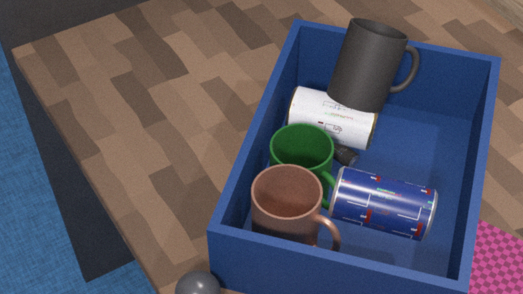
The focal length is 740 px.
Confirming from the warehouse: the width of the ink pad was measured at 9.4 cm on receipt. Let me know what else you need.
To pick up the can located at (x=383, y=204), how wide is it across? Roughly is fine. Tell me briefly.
Looks like 6 cm.

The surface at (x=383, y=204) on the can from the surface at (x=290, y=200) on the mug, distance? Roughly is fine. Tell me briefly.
Approximately 14 cm.

